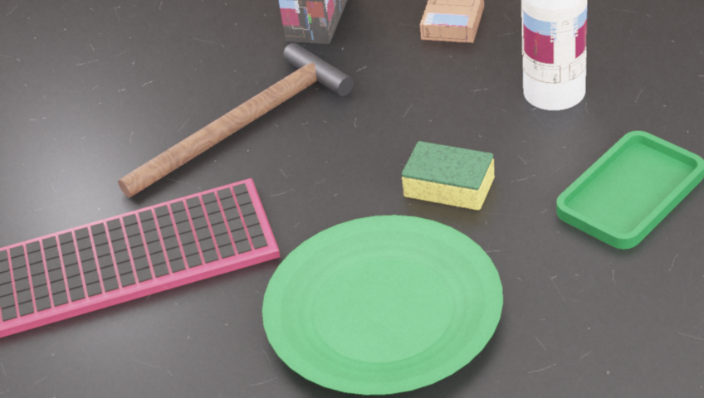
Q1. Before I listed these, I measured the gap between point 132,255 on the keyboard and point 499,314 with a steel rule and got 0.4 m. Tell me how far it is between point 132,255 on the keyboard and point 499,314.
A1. 0.4 m

